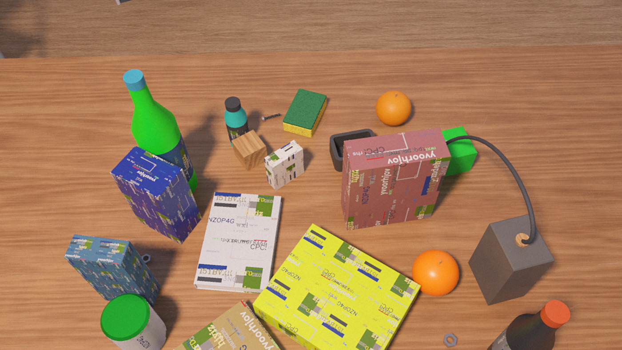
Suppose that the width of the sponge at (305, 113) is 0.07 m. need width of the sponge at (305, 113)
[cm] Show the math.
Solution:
True span ≈ 7.0 cm, as given
So the width is 7.0 cm.
